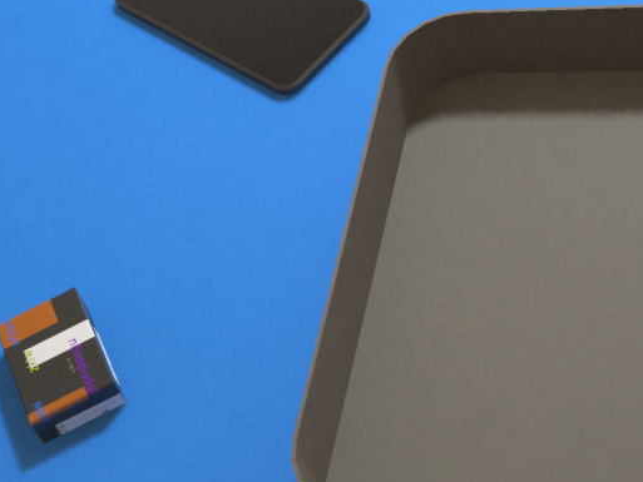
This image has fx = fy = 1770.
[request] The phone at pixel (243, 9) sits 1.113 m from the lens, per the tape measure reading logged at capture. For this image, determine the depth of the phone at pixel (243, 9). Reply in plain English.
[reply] According to the information above, 1.113 m.
